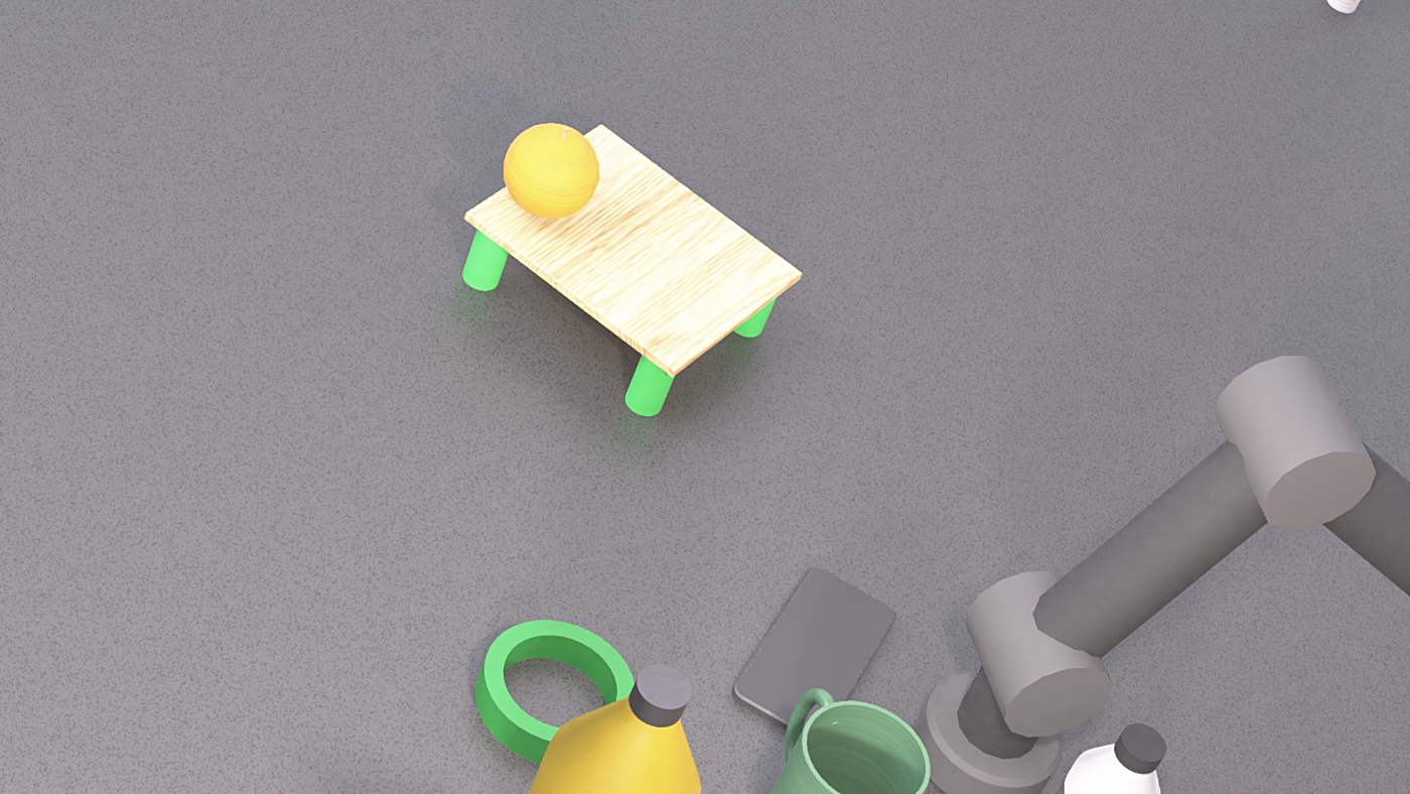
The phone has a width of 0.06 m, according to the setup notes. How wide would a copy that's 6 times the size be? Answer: 0.36 m
